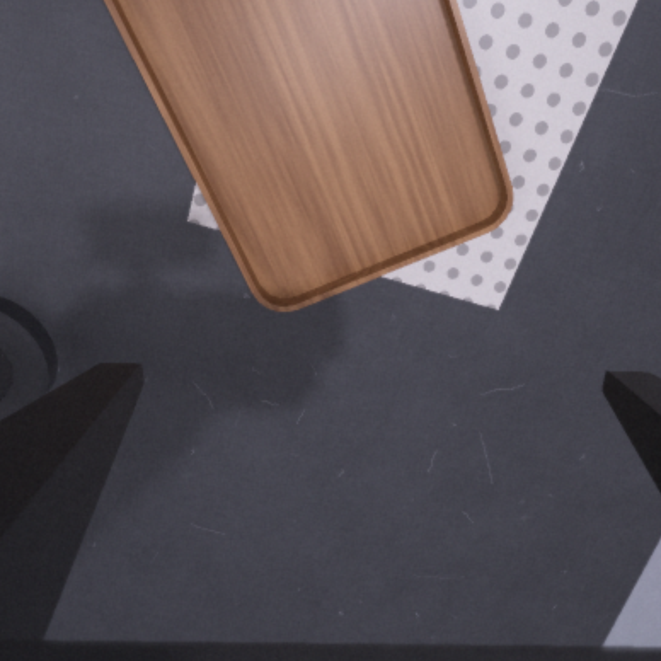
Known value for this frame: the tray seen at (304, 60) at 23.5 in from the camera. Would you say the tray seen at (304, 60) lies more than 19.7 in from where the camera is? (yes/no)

yes

